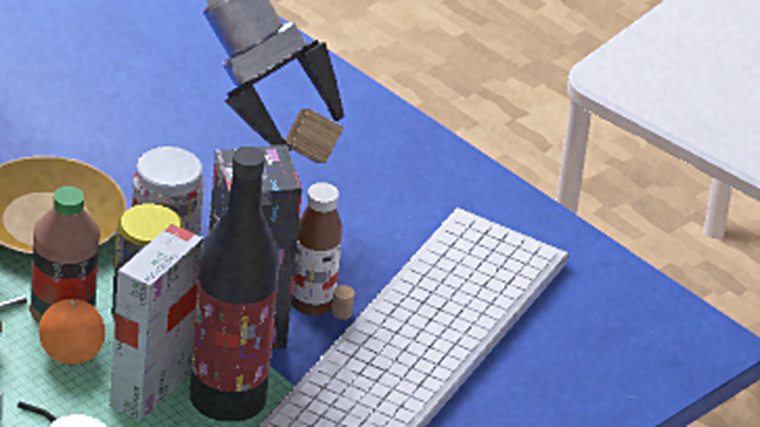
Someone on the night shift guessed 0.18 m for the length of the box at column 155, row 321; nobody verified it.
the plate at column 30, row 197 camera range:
4.6 m
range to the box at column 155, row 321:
4.28 m
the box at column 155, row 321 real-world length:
0.19 m
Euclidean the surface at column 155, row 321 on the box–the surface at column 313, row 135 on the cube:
0.35 m
